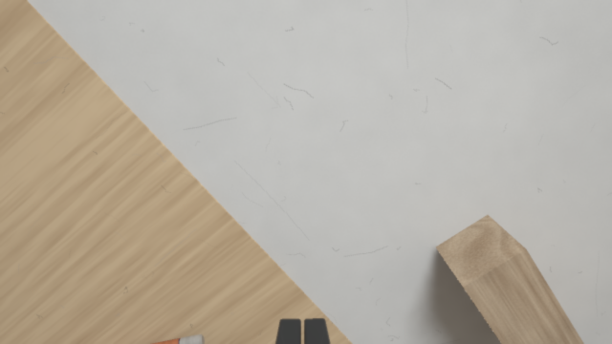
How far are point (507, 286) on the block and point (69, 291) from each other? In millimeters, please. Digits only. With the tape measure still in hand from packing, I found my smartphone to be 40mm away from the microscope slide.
229
